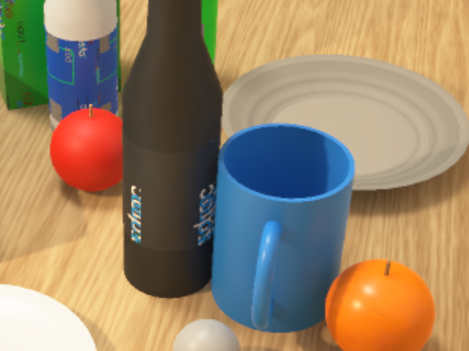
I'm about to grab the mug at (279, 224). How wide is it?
0.076 m.
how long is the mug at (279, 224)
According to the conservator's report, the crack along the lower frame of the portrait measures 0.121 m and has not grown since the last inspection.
0.13 m.
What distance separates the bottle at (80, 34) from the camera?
0.787 m.
